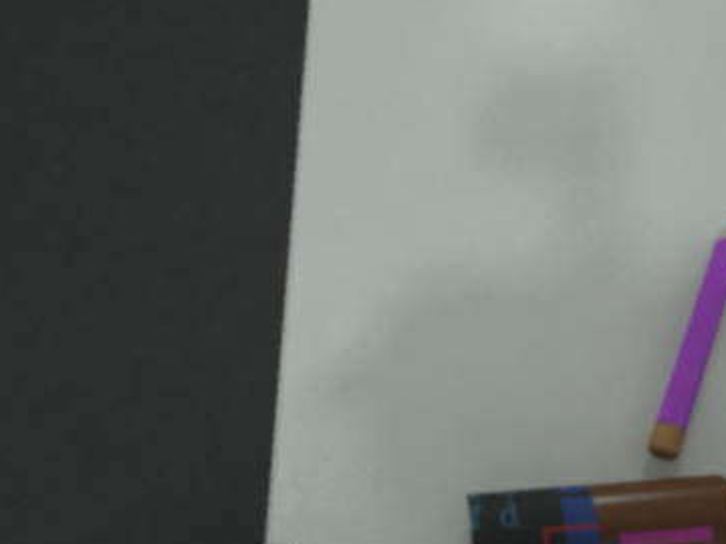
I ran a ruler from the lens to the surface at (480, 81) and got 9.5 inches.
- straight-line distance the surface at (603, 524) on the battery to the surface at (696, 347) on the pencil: 2.6 inches.
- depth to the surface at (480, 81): 9.5 inches.
